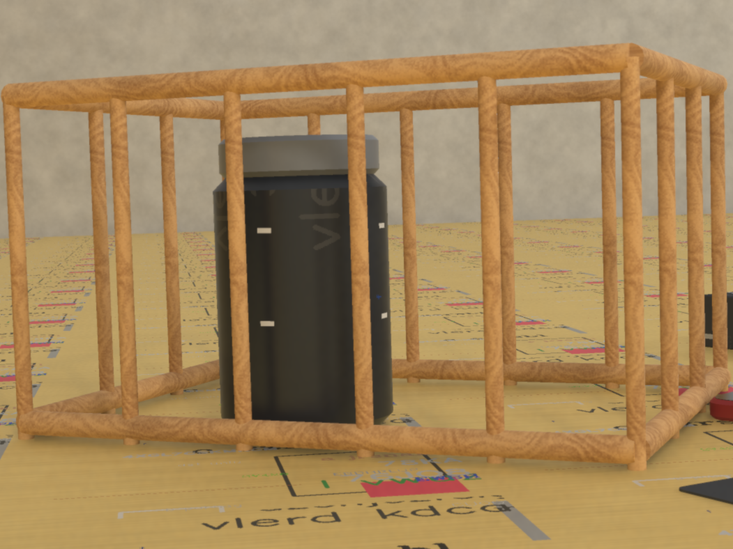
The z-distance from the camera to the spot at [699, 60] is 126.3 in.
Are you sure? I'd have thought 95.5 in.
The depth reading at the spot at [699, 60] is 126.3 in.
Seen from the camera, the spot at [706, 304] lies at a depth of 31.2 in.
